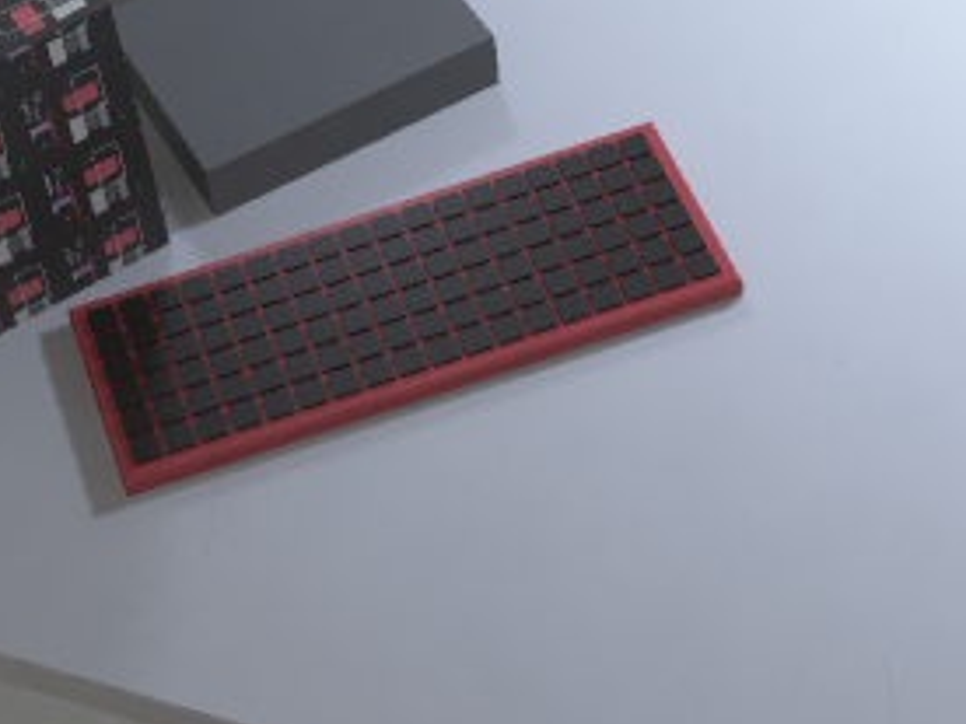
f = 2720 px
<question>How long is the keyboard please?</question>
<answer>about 0.35 metres</answer>
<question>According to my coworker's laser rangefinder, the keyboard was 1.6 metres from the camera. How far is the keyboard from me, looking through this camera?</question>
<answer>1.6 metres</answer>
